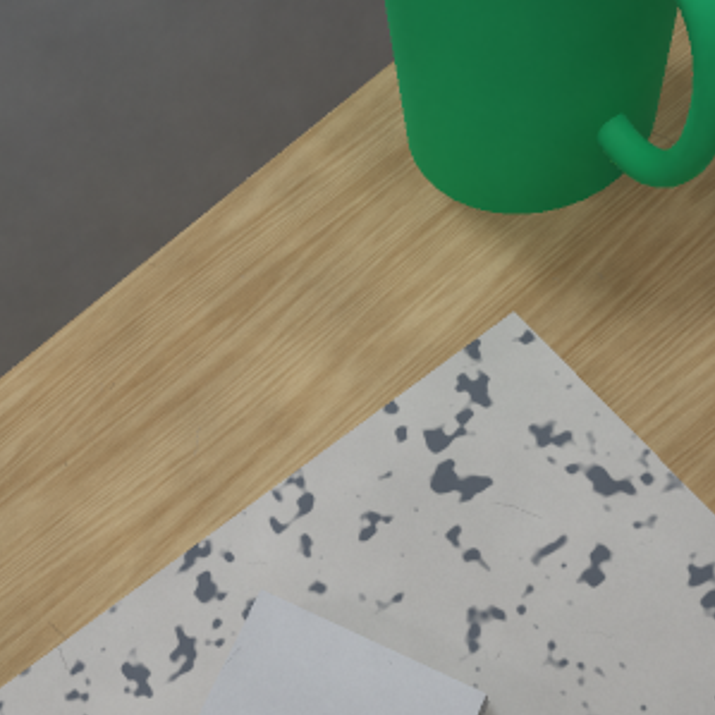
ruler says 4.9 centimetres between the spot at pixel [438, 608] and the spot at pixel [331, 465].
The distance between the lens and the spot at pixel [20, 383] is 26.5 centimetres.
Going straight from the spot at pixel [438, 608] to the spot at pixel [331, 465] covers 4.9 centimetres.
